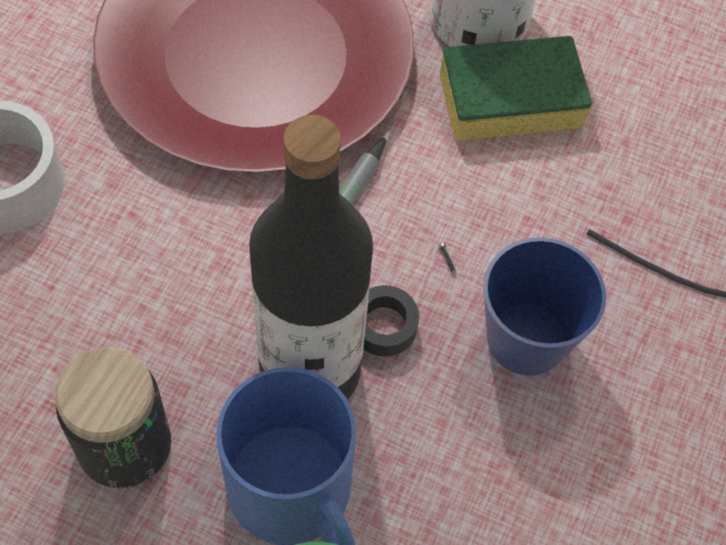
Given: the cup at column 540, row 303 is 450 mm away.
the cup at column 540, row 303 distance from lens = 450 mm.
